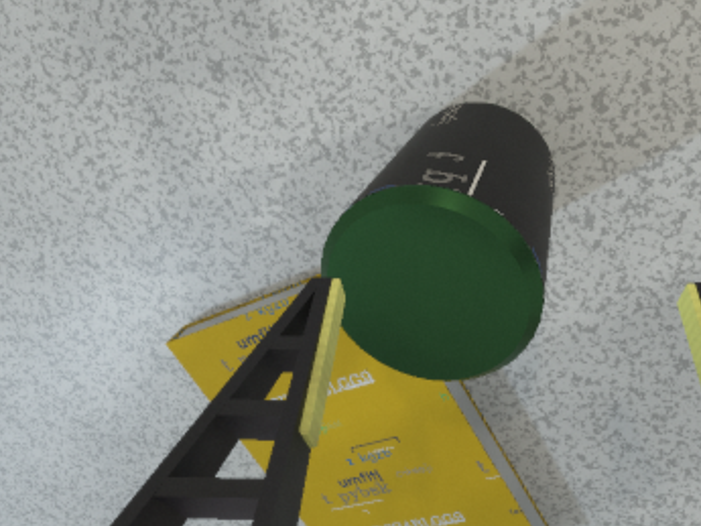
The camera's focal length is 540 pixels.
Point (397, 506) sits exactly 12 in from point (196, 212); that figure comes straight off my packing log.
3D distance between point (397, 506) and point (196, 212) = 12 in
